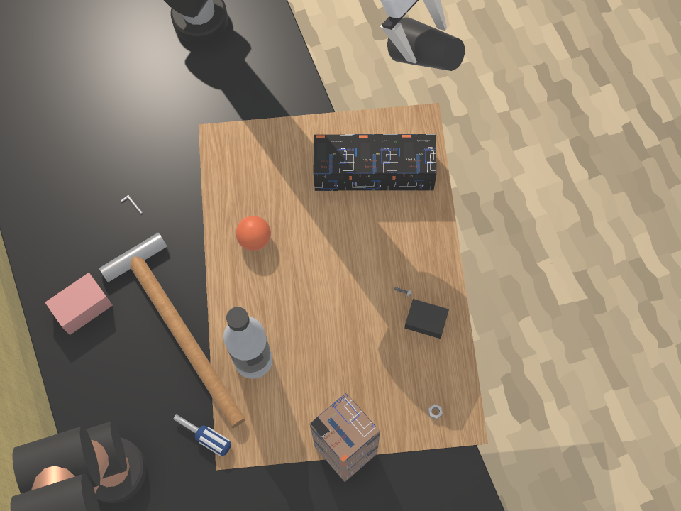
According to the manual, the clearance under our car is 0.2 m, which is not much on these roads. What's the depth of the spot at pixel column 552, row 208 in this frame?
2.4 m
